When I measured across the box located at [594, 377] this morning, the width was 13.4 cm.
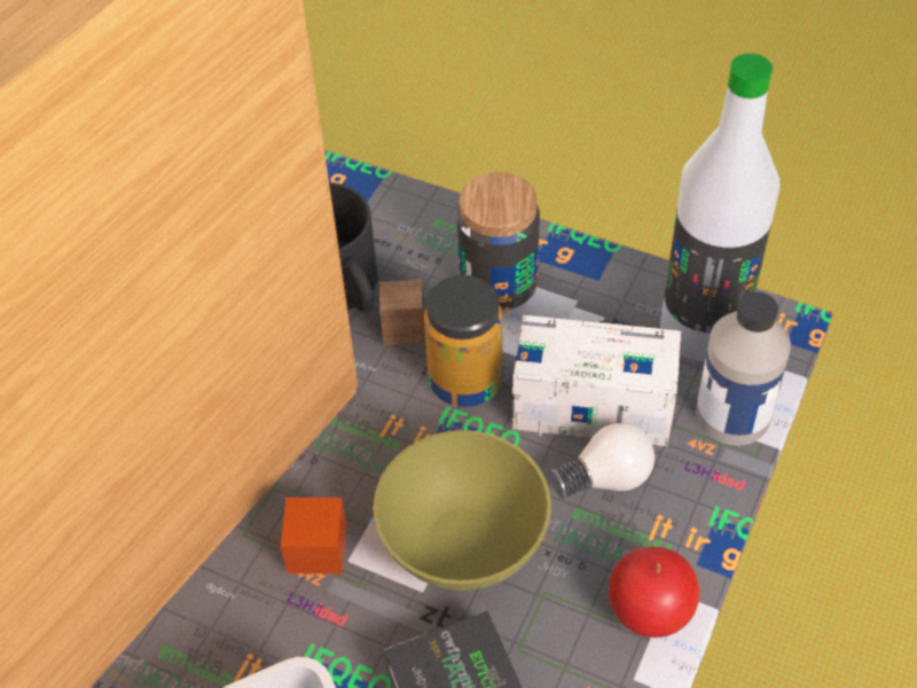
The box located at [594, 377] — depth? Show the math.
True span = 13.4 cm (as stated)
Opposite edges: (515, 371), (675, 389)
Span in pixels = √((675 - 515)² + (389 - 371)²) = 161 px
Focal length ≈ 1360 px
Distance from the camera = focal length · true span / span in pixels = 1360 · 13.4 / 161 = 113.2 cm
